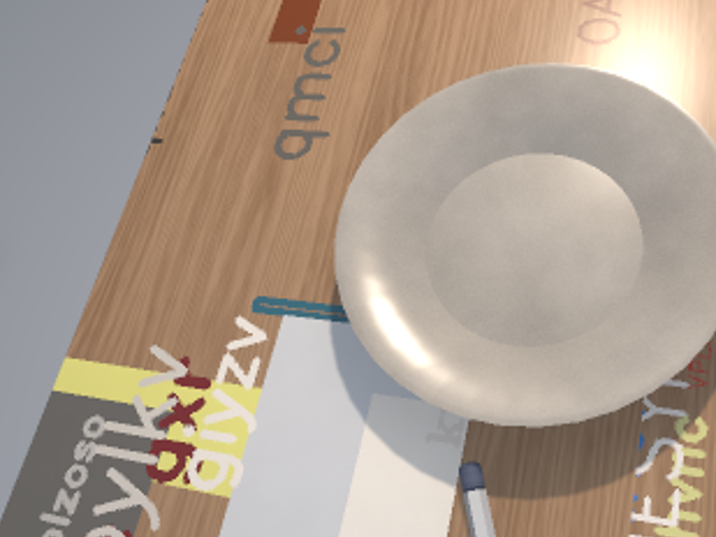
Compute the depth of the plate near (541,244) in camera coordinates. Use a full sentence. The plate near (541,244) has a depth from the camera of 261 mm.
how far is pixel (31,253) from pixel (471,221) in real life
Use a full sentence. The vector from pixel (471,221) to pixel (31,253) has a length of 1331 mm.
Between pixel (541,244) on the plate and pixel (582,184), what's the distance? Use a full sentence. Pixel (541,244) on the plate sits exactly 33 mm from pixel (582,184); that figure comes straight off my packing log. Between pixel (541,244) on the plate and pixel (582,184), the distance is 33 mm.
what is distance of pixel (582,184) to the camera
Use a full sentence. The distance from the camera to pixel (582,184) is 292 mm.
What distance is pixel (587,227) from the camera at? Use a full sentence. The range from the camera to pixel (587,227) is 283 mm.
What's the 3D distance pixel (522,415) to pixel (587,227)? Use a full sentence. Between pixel (522,415) and pixel (587,227), the distance is 88 mm.
